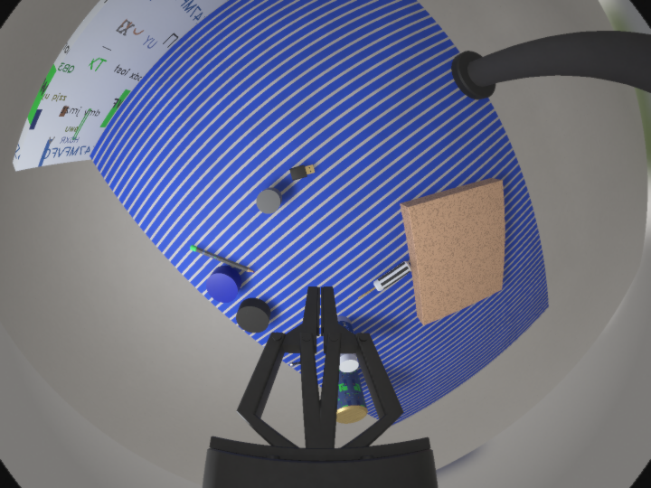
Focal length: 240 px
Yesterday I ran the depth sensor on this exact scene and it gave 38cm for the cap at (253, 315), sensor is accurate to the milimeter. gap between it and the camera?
38cm
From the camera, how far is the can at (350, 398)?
37cm
